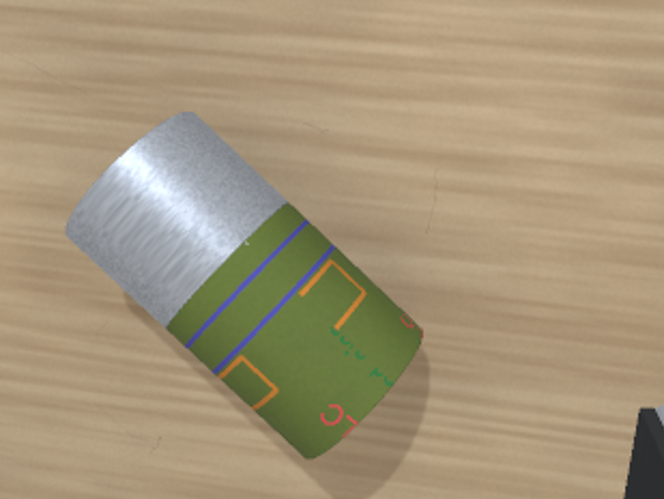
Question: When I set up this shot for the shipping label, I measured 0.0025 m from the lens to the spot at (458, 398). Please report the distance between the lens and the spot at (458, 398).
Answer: About 0.161 m, going by the photo. Is 0.0025 m a typo?

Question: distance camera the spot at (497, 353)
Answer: 0.157 m

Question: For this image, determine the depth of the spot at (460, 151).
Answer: 0.148 m

